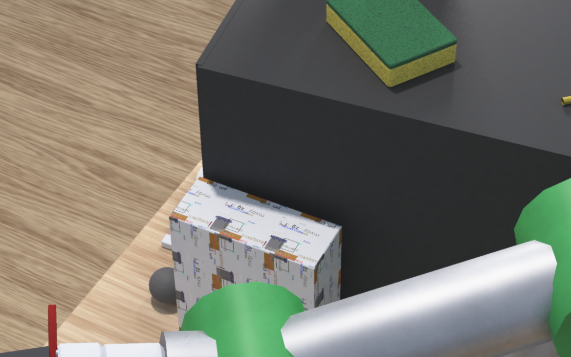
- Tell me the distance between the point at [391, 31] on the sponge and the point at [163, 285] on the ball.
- 40.7 cm
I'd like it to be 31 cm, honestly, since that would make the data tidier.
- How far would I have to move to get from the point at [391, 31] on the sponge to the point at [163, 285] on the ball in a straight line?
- 40.7 cm
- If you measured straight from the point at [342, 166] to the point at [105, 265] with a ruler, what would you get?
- 144.8 cm
